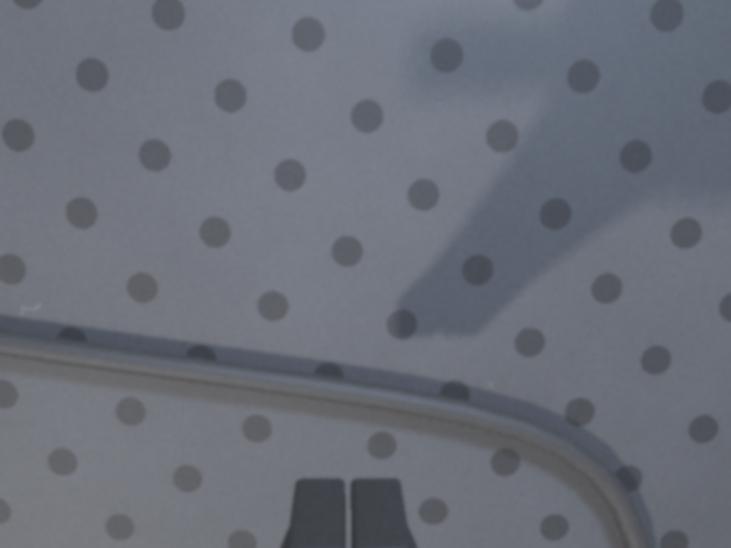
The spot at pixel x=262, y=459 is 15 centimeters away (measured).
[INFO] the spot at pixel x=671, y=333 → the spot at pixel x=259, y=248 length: 10.1 centimeters
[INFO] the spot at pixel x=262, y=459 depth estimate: 15 centimeters
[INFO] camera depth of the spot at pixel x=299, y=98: 13.7 centimeters
